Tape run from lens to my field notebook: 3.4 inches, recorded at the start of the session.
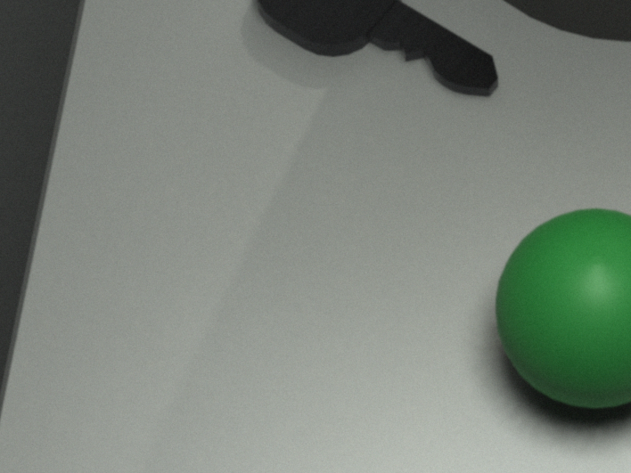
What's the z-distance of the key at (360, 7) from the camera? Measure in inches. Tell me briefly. Looks like 20.1 inches.
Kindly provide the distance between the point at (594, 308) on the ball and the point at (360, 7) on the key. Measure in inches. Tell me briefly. Around 3.1 inches, point to point.
